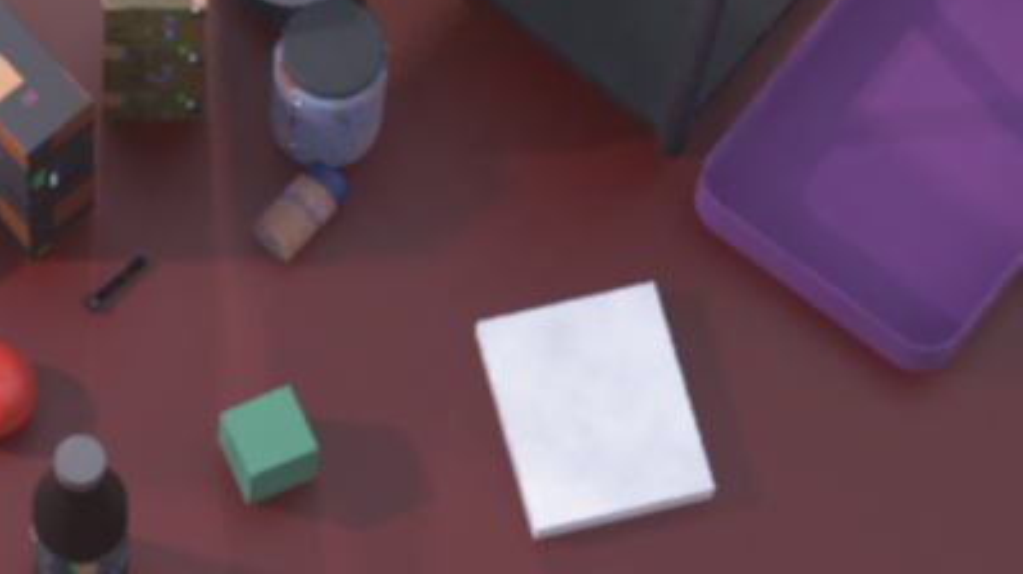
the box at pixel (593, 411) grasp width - 0.12 metres.
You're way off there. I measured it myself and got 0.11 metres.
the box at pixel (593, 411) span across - 0.11 metres.
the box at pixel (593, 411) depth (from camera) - 3.19 metres.
